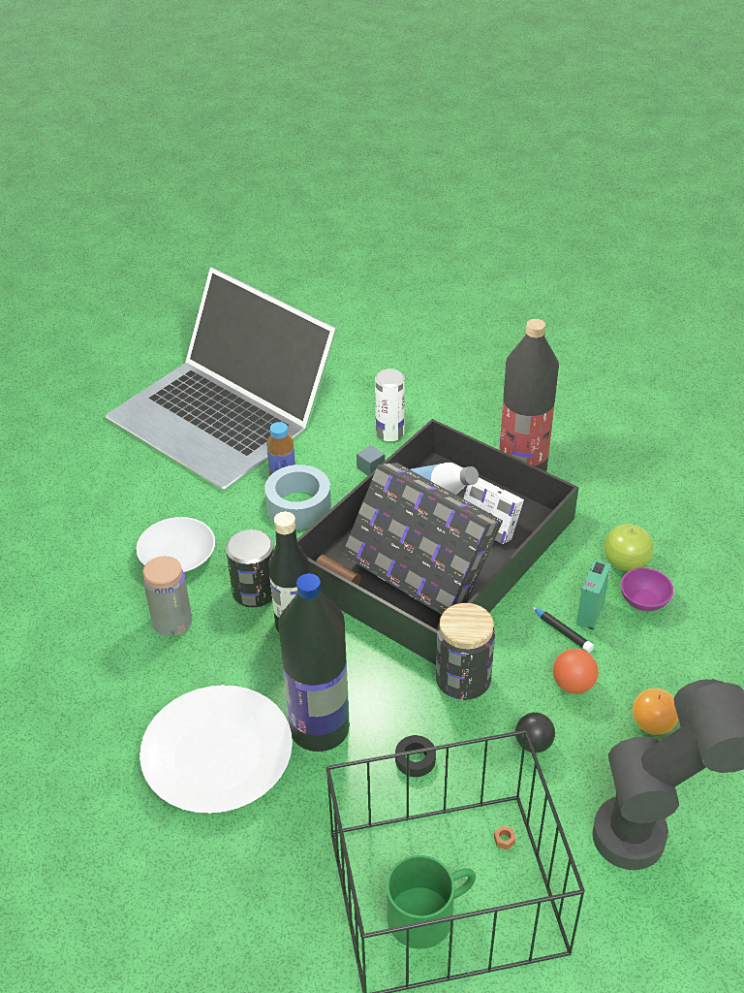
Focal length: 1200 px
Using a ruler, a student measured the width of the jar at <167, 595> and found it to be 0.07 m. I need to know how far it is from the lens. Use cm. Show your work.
True size: about 7.0 cm (as stated)
Edges: (147, 599), (187, 592)
Apparent size = sqrt((187 - 147)^2 + (599 - 592)^2) = 41 px
Depth = focal length * true size / apparent size = 1200 * 7.0 / 41 = 204.9 cm
